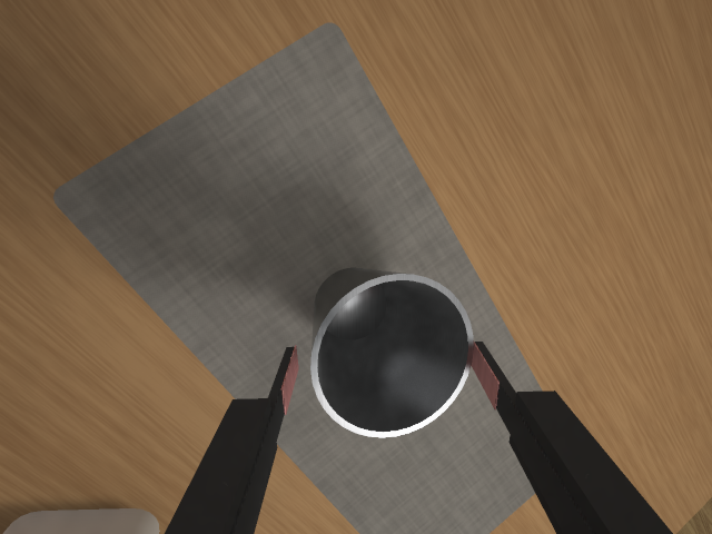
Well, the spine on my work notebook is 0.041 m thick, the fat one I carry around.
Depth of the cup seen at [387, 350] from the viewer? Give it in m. 0.217 m
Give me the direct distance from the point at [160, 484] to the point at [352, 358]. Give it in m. 0.162 m
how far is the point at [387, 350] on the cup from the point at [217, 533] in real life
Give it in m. 0.147 m
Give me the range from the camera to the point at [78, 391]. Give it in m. 0.206 m
